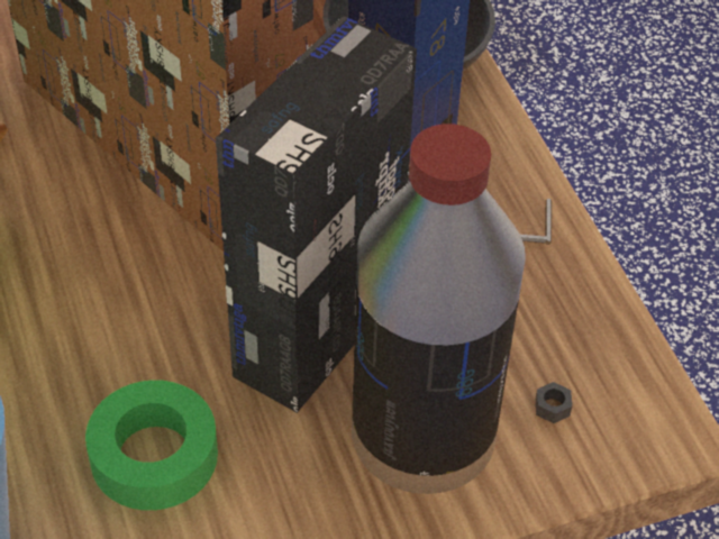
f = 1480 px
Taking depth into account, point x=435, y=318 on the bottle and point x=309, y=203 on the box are 7.2 cm apart.
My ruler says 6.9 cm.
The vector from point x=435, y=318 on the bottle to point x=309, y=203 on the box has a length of 6.9 cm.
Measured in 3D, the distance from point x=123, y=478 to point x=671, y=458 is 23.8 cm.
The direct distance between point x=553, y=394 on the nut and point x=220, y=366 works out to 15.2 cm.
